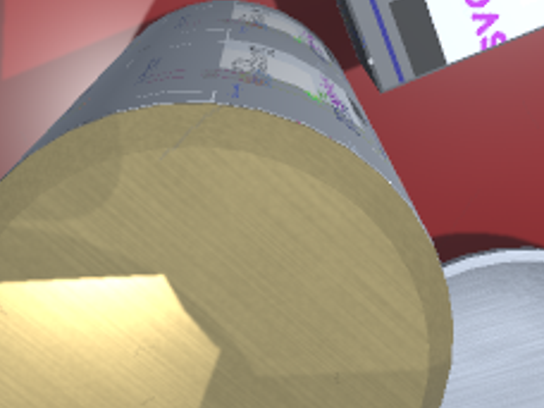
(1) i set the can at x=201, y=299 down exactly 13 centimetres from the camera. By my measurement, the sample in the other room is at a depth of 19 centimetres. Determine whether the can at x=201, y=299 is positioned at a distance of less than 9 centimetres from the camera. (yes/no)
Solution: No
